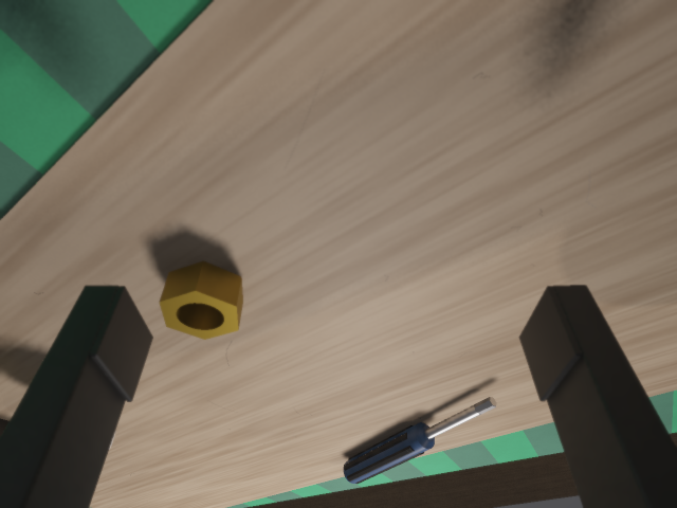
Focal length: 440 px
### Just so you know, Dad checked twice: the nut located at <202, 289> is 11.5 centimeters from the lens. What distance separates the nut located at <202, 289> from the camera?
11.5 centimeters

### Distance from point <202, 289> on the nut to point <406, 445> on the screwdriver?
about 13.2 centimeters

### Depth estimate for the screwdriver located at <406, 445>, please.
about 19.9 centimeters

